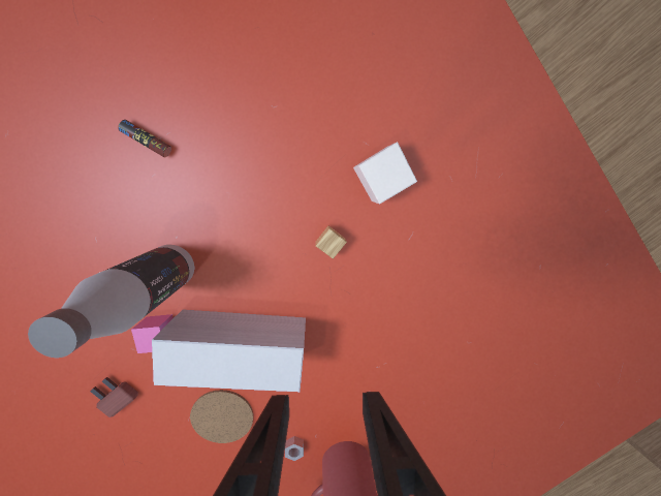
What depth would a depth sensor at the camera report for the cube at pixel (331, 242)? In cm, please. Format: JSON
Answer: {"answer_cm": 33}
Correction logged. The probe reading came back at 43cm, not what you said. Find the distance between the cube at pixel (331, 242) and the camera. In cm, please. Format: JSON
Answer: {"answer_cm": 43}
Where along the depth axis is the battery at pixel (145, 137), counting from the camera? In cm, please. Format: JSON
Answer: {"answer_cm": 40}
